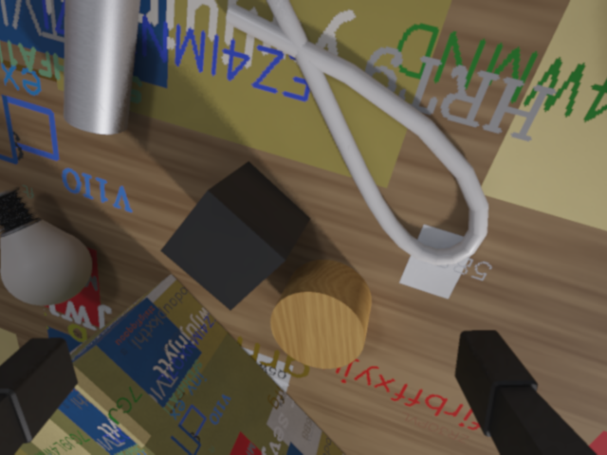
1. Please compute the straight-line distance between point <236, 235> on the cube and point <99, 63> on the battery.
7.2 cm
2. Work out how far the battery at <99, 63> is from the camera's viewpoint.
12.4 cm
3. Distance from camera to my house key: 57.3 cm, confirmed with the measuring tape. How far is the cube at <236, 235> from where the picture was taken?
12.1 cm
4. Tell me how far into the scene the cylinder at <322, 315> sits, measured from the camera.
13.8 cm
